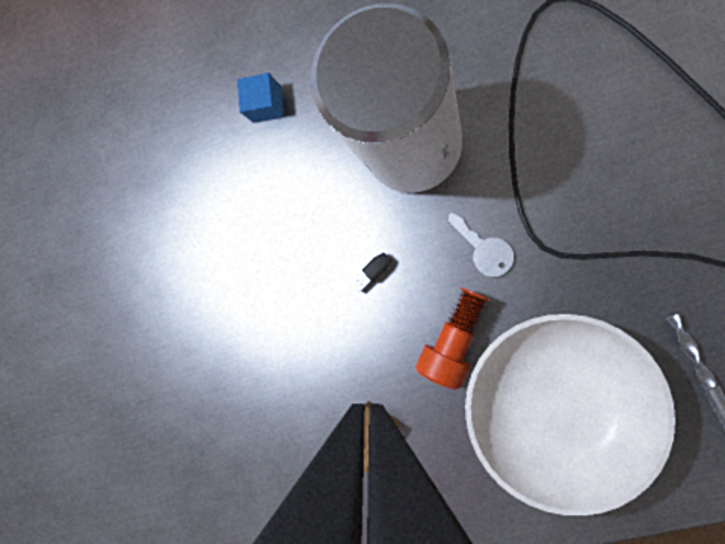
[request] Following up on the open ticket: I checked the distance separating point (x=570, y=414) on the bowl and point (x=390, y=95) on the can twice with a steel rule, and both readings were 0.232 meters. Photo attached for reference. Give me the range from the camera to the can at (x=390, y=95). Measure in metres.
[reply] 0.262
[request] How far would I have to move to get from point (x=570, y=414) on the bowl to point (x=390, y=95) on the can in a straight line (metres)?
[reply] 0.232
